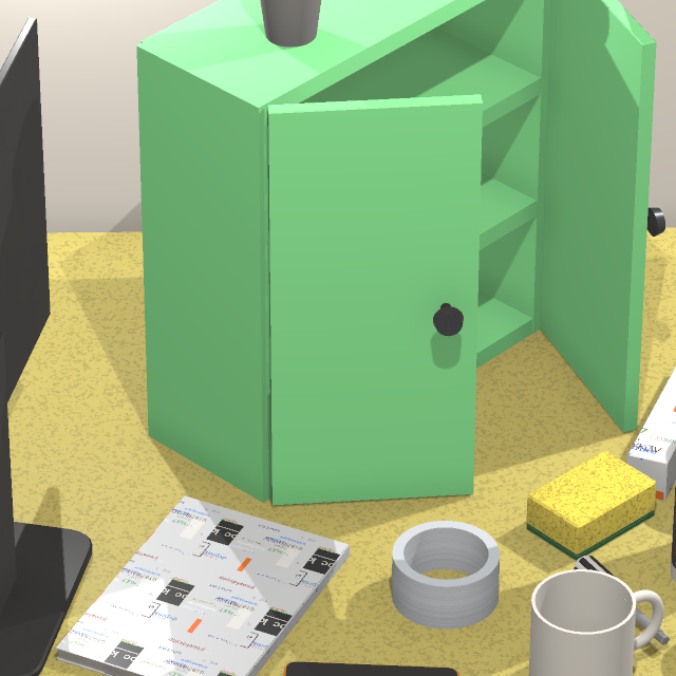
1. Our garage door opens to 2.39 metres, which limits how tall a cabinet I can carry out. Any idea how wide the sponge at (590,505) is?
about 0.08 metres
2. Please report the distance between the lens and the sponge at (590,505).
about 3.9 metres
